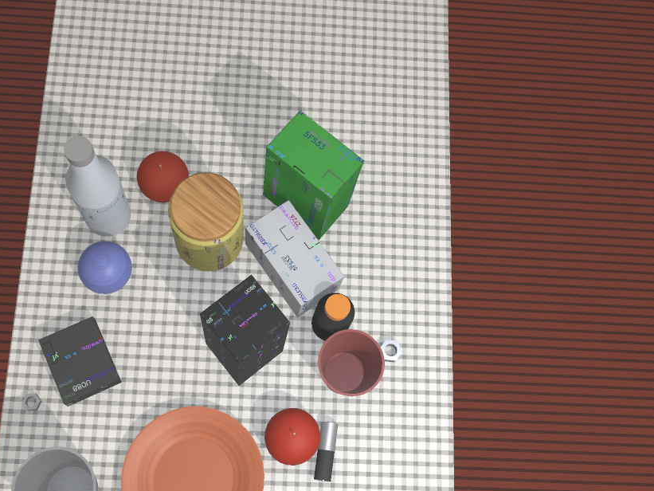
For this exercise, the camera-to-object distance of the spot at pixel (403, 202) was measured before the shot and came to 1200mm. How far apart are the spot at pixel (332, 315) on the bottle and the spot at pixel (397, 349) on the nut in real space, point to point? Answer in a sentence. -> Between the spot at pixel (332, 315) on the bottle and the spot at pixel (397, 349) on the nut, the distance is 127mm.
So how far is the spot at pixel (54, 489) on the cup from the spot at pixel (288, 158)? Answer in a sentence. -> From the spot at pixel (54, 489) on the cup to the spot at pixel (288, 158) it is 470mm.
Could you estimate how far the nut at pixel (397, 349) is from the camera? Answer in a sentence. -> The nut at pixel (397, 349) has a depth from the camera of 1132mm.
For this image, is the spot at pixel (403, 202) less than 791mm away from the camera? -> no
